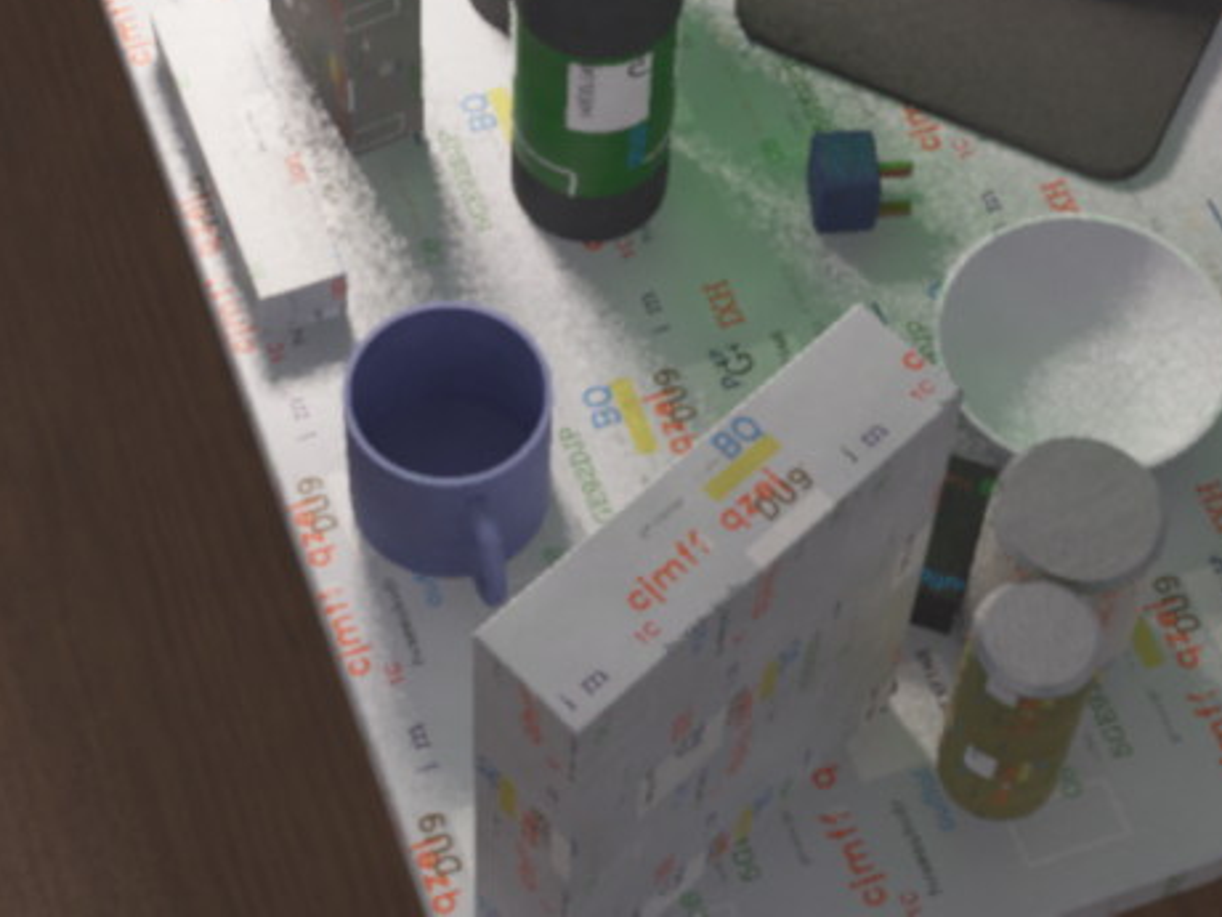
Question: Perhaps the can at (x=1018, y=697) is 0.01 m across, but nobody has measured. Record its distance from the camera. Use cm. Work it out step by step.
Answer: True size ≈ 5.1 cm
Edge pixels: (957, 683), (1080, 717)
Size in pixels = √((1080 - 957)² + (717 - 683)²) = 128 px
Focal length ≈ 3400 px
Depth = focal length · true size / size in pixels = 3400 · 5.1 / 128 = 135.5 cm
